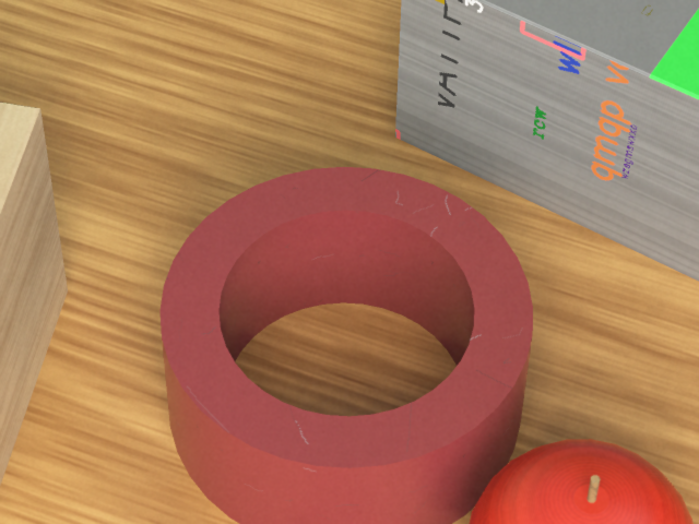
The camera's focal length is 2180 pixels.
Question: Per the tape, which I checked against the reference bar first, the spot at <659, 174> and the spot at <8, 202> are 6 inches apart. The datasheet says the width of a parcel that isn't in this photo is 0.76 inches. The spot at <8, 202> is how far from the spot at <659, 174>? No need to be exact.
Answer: 6 inches

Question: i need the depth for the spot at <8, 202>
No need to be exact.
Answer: 18 inches

